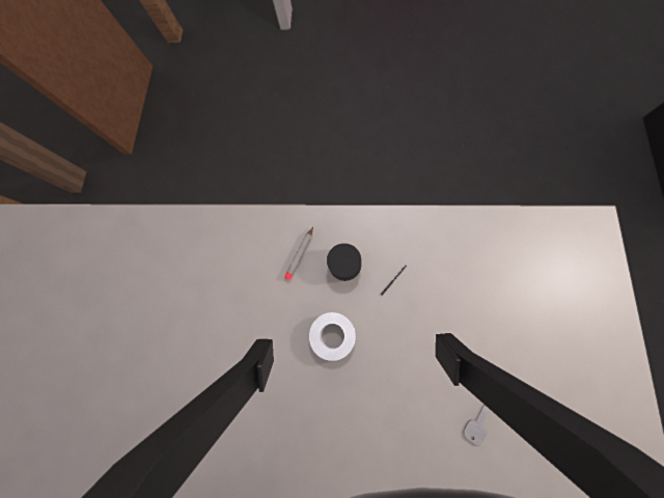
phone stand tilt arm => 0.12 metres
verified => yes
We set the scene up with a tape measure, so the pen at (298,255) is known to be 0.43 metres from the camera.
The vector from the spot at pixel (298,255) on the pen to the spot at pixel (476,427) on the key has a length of 0.309 metres.
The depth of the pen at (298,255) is 0.43 metres.
